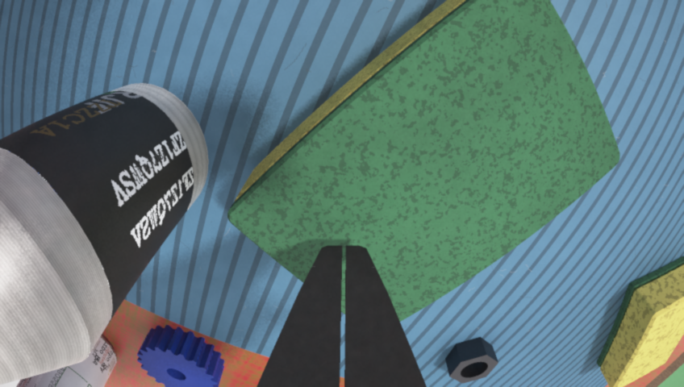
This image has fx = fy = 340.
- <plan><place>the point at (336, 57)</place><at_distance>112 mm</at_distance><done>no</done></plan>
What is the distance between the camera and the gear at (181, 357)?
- 158 mm
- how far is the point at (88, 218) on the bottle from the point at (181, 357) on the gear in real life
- 136 mm
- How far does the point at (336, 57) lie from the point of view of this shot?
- 107 mm
